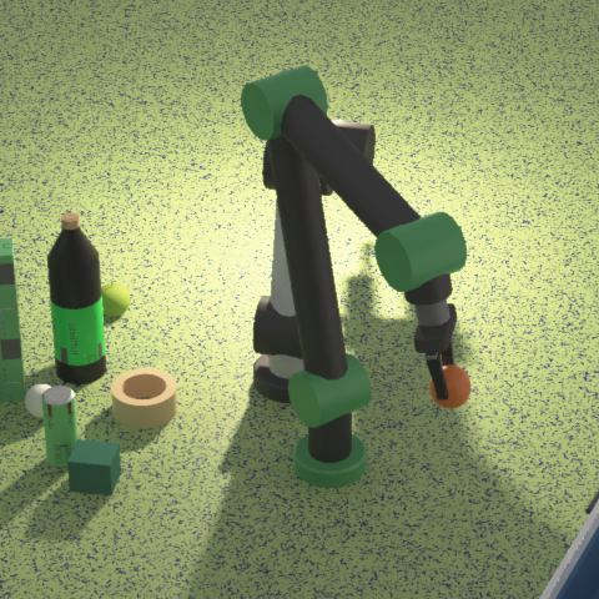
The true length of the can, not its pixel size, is 0.5 ft.
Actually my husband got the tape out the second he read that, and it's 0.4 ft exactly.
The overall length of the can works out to 0.4 ft.
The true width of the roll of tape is 0.3 ft.
